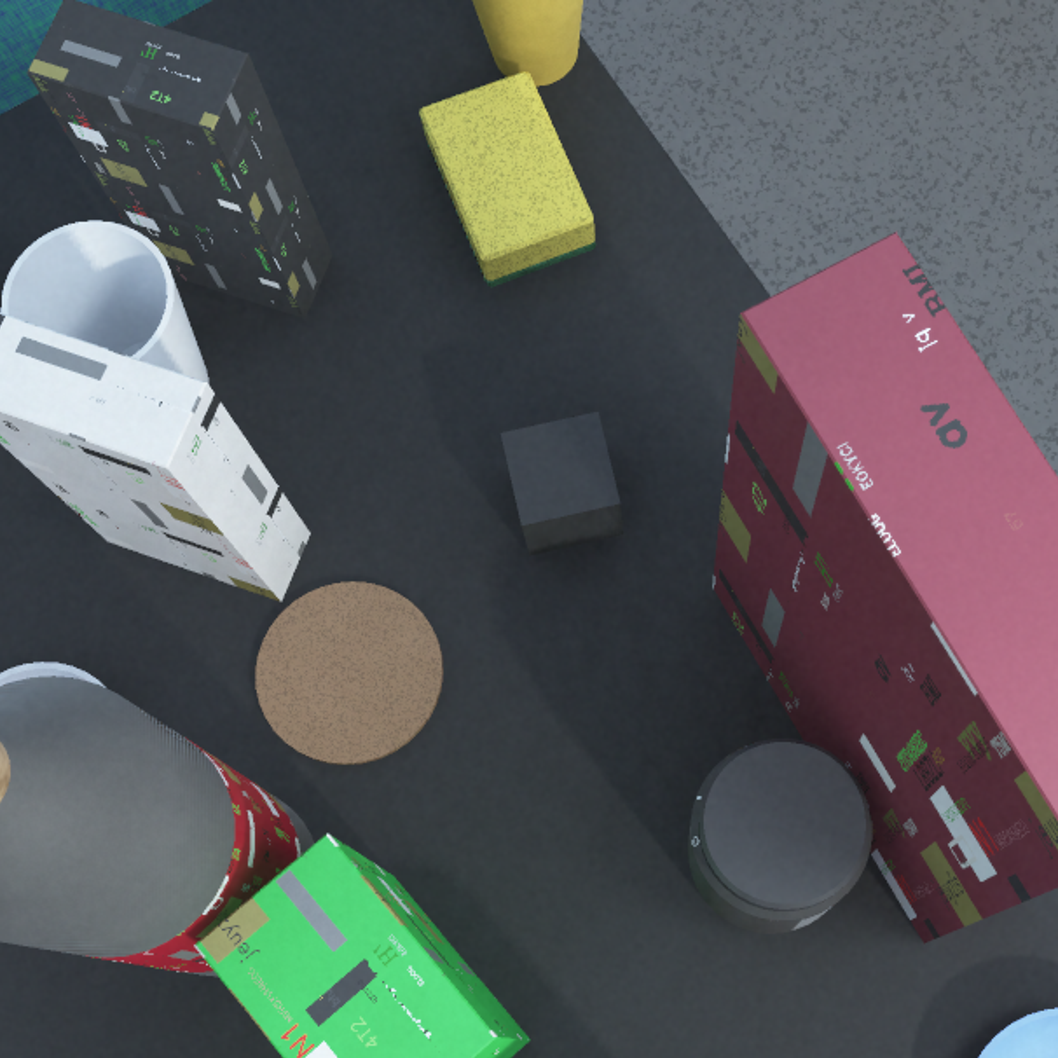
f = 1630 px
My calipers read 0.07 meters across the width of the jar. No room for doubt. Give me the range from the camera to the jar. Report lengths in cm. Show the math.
True span = 7.0 cm, as given
Opposite edges: (690, 836), (872, 836)
Span in the image = 872 - 690 = 182 px
Depth = focal length × true span / span in the image = 1630 × 7.0 / 182 = 62.7 cm
